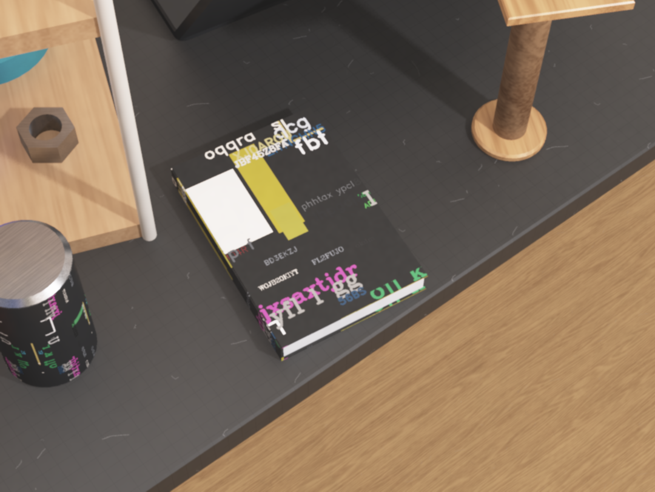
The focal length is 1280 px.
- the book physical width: 125 mm
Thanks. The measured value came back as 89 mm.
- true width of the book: 89 mm
